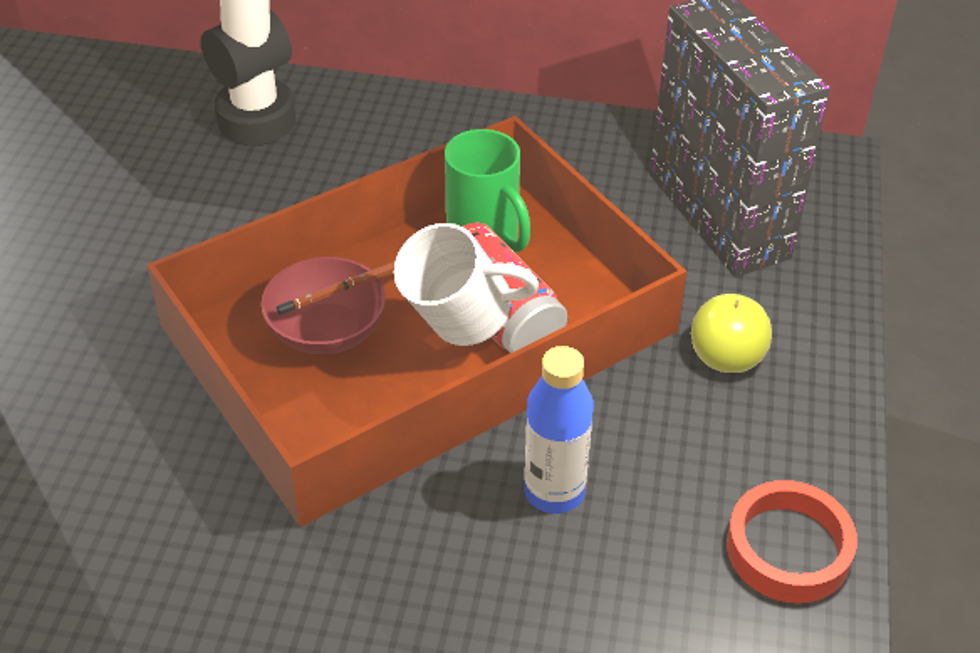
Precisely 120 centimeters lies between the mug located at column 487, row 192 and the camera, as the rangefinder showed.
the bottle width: 4.6 centimeters.
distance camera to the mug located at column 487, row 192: 120 centimeters.
